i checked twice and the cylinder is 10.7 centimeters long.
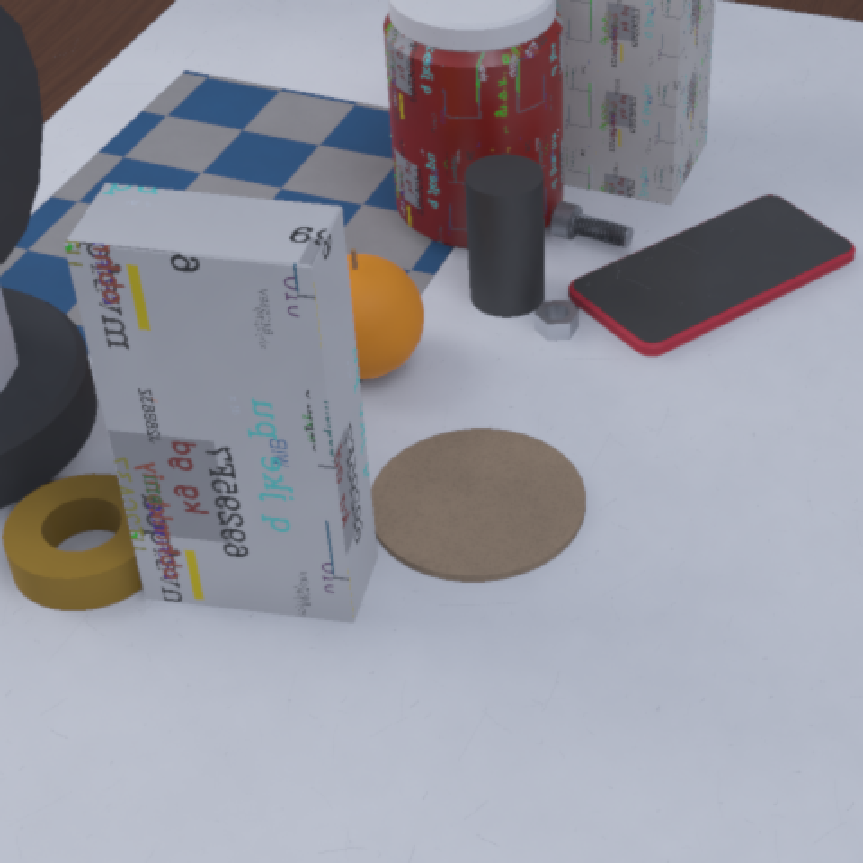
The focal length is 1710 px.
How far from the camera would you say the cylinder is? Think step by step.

Physical size ≈ 10.7 cm (given)
Opposite edges: (504, 155), (504, 317)
Size in pixels = 317 - 155 = 162 px
Distance = focal length · physical size / size in pixels = 1710 · 10.7 / 162 = 112.9 cm
